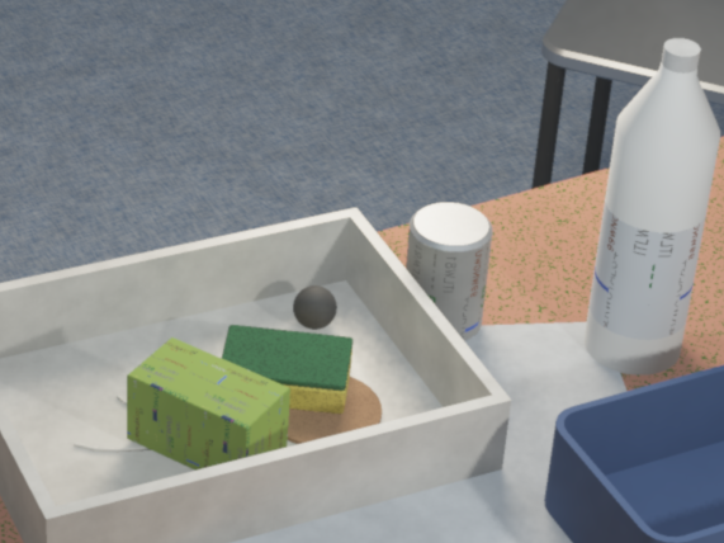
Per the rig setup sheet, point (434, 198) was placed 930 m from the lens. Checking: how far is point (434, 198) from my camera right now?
Roughly 3.7 m. The 930 m figure must have the wrong number or unit.
